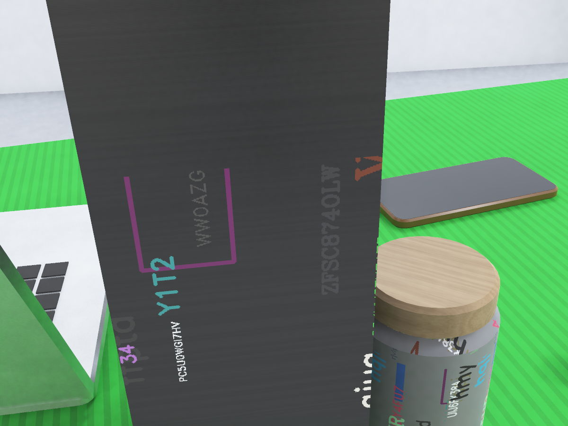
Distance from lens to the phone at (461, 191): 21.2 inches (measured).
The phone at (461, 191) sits 21.2 inches from the camera.
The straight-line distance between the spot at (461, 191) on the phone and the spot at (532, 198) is 2.3 inches.
